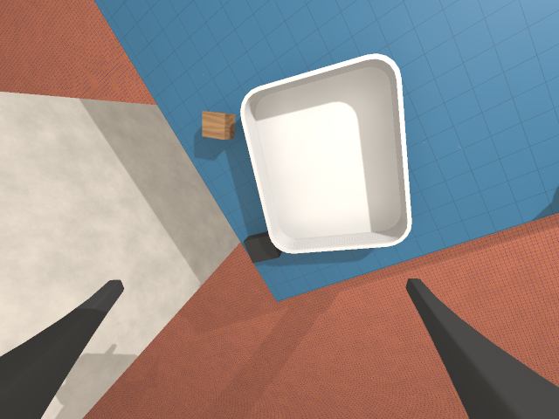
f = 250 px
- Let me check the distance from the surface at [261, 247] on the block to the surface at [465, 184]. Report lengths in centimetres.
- 26cm
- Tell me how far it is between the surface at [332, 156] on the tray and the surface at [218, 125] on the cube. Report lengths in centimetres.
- 14.3cm
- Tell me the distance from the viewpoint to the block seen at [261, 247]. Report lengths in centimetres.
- 35.7cm
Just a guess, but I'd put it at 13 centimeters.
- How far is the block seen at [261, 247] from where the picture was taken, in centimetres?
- 35.7cm
